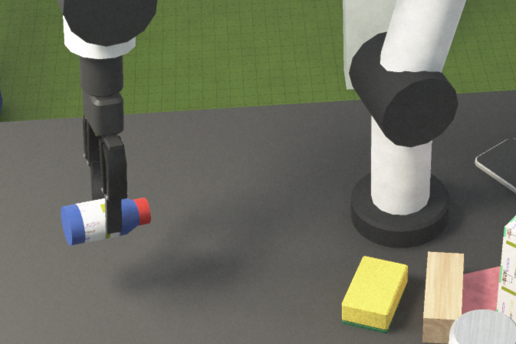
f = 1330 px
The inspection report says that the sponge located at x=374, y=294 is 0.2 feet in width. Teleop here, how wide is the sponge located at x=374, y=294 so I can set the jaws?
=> 0.2 feet
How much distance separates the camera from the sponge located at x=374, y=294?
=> 5.1 feet
